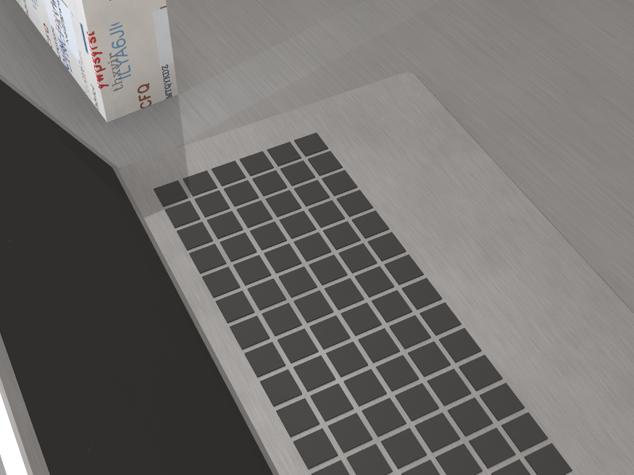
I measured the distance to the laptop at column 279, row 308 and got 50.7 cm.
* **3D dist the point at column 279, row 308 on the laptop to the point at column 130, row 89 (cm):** 20.1
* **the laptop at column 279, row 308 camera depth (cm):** 50.7
